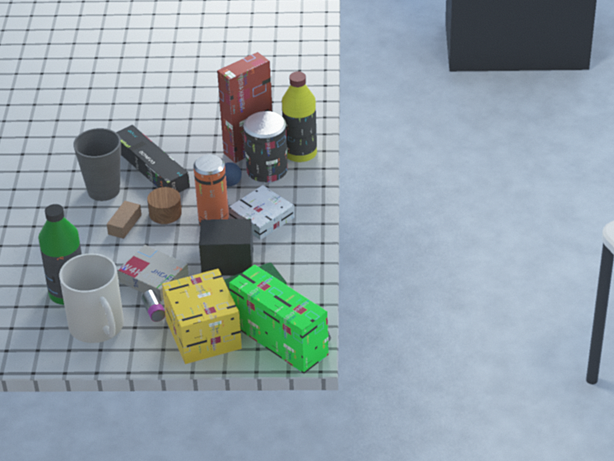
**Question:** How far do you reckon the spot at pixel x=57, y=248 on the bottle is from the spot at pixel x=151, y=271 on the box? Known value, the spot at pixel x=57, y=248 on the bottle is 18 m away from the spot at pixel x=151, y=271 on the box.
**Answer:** That 18 m doesn't fit this picture. I'd estimate 18 cm.

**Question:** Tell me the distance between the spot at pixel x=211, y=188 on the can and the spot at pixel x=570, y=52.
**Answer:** 214 cm

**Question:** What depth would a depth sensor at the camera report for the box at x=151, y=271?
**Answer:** 268 cm

